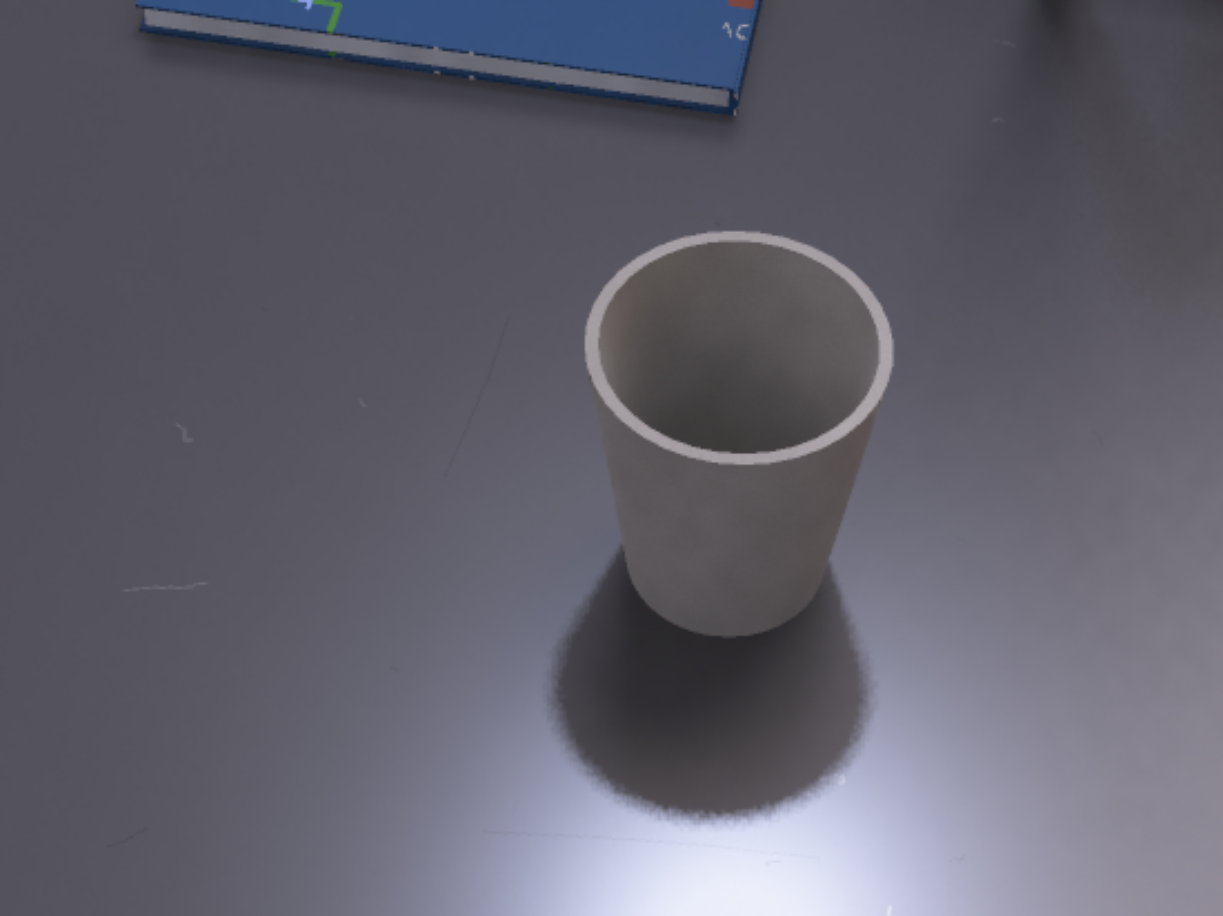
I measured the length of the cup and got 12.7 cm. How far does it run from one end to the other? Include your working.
Physical size = 12.7 cm, as given
Answer: 12.7 cm
